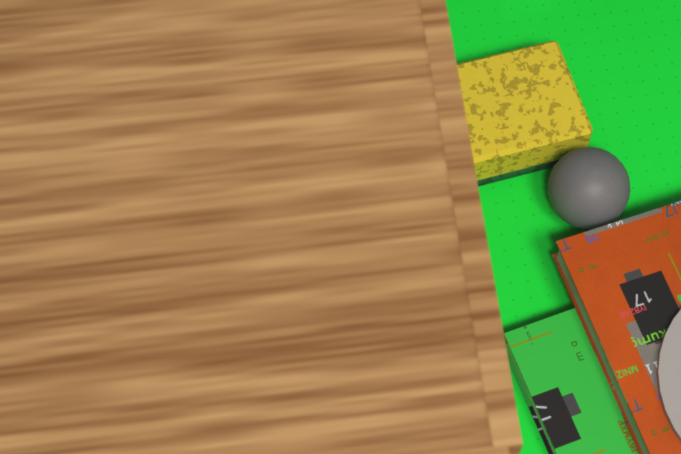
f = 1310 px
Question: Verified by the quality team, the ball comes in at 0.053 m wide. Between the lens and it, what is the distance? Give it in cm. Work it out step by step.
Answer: Real size ≈ 5.3 cm (your figure)
Edges: (549, 200), (628, 174)
Size in pixels = √((628 - 549)² + (200 - 174)²) = 83 px
Distance = focal length × real size / size in pixels = 1310 × 5.3 / 83 = 83.7 cm
